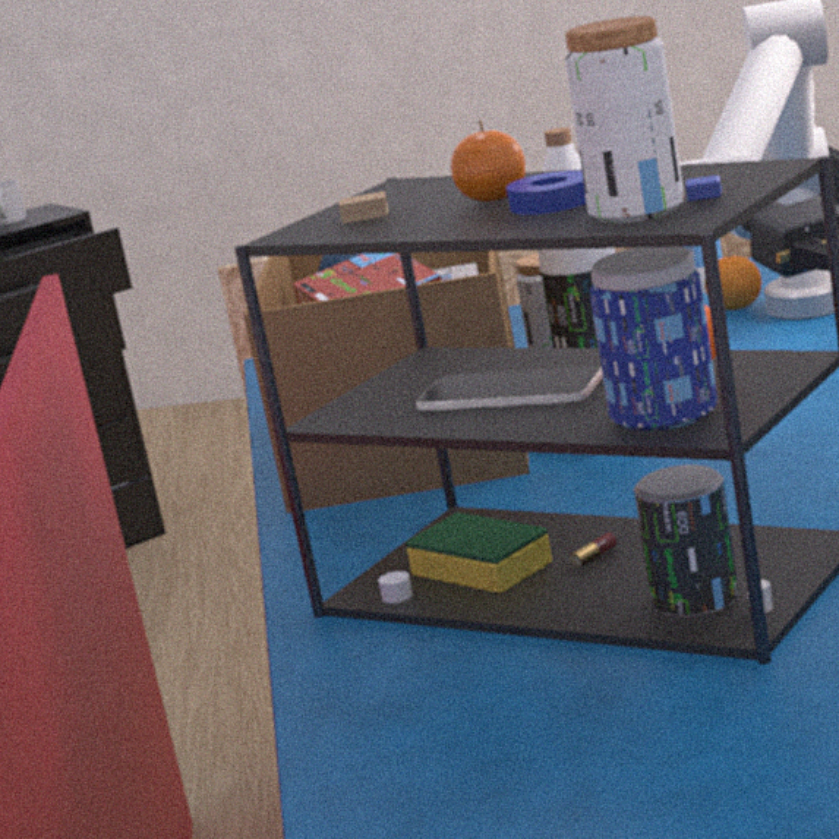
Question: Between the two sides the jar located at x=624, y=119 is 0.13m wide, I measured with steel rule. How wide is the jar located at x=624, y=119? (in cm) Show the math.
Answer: True size = 13.0 cm, as given
No estimate is needed, so the answer is 13.0 cm.
